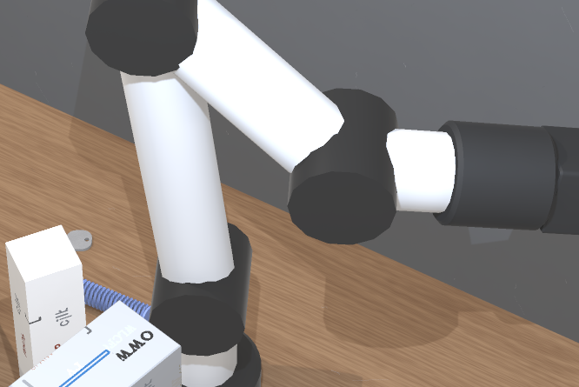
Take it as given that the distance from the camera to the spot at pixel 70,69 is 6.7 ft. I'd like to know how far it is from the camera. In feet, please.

6.7 ft

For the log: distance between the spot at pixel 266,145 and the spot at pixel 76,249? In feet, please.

1.4 ft

